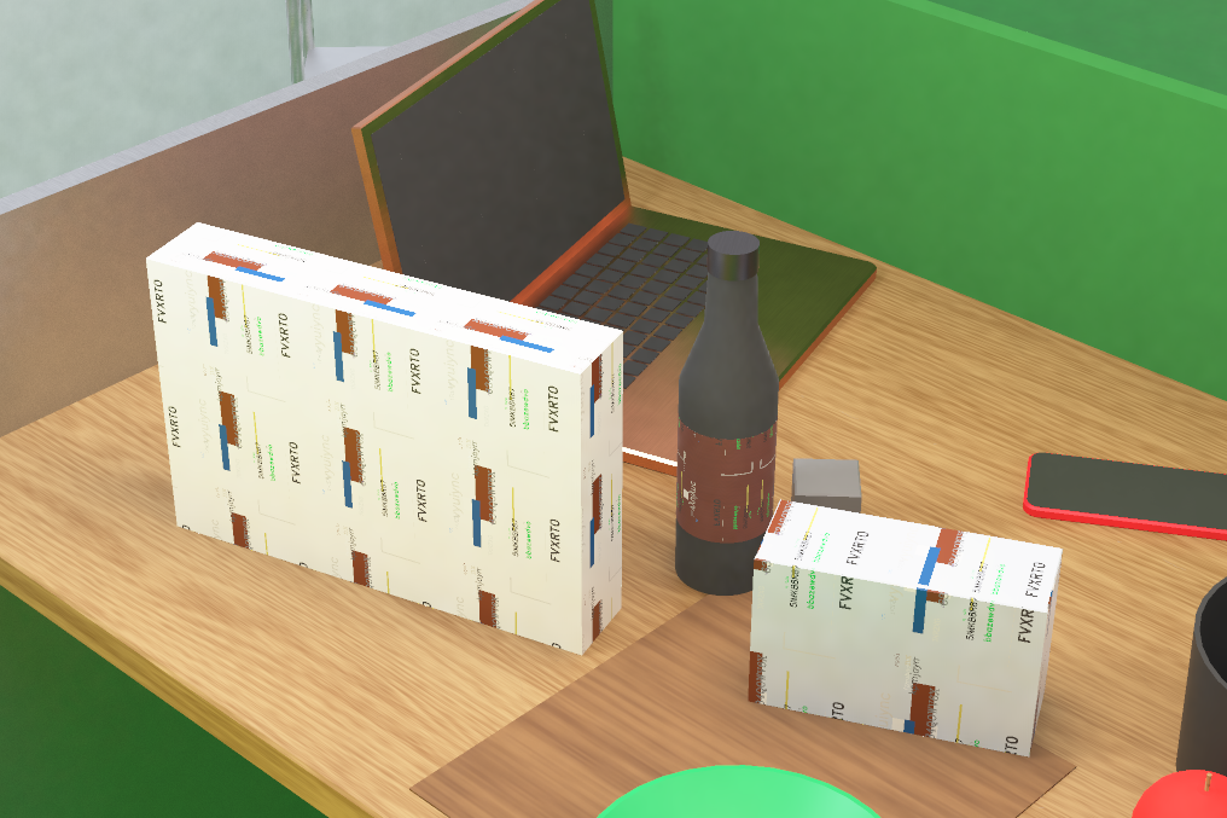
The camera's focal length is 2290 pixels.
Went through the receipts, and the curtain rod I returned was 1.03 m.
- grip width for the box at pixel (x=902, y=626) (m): 0.12
